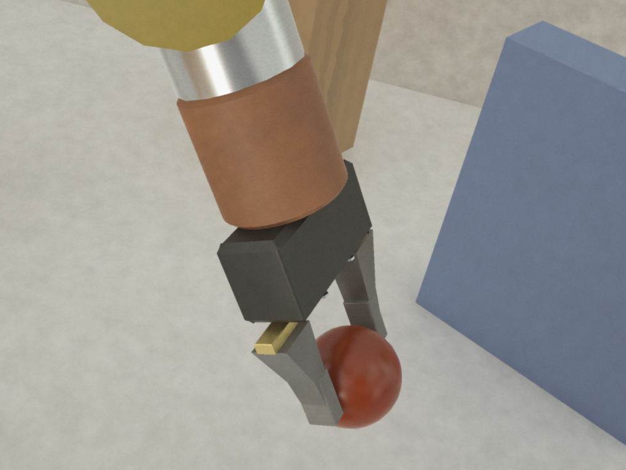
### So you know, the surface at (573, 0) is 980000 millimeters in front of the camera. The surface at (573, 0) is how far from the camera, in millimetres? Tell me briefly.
I think there's been a mix-up: it looks like 3200 millimeters, not 980000 millimeters.

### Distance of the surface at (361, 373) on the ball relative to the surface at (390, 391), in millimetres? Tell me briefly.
I'd say 21 millimeters.

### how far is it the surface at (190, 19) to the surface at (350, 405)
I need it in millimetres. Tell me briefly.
~210 millimeters

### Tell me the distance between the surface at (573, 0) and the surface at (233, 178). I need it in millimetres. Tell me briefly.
roughly 3211 millimeters

